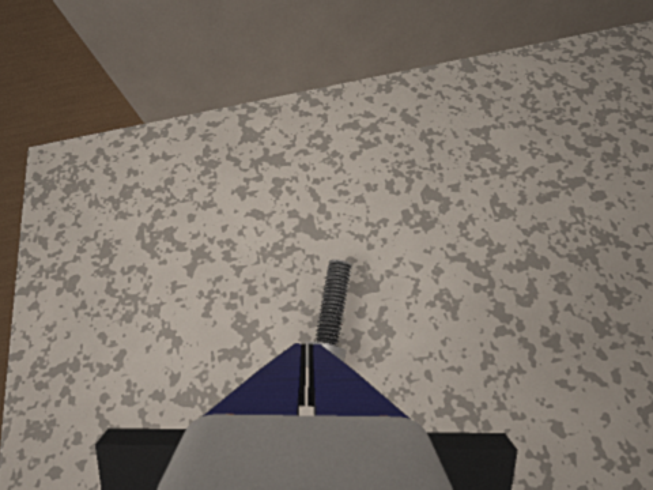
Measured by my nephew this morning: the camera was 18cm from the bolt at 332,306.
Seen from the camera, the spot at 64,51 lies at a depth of 88cm.
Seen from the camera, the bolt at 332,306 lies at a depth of 18cm.
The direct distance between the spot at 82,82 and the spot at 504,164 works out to 105cm.
